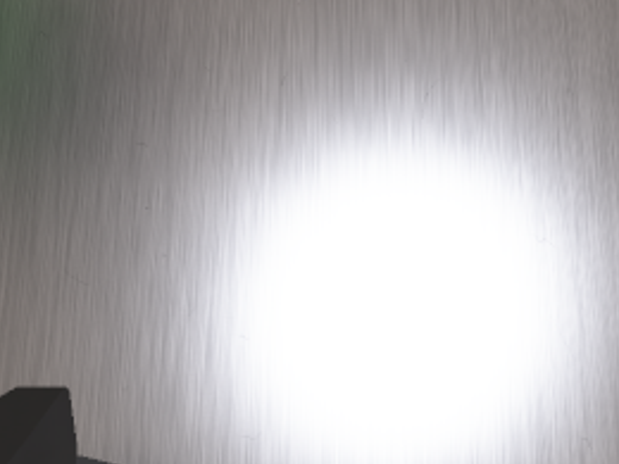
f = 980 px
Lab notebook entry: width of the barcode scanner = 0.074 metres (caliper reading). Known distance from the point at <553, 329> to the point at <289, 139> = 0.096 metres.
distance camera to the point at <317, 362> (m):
0.272
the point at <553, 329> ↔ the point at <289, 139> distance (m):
0.096
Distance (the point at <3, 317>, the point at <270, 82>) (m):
0.1
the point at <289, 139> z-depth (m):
0.288
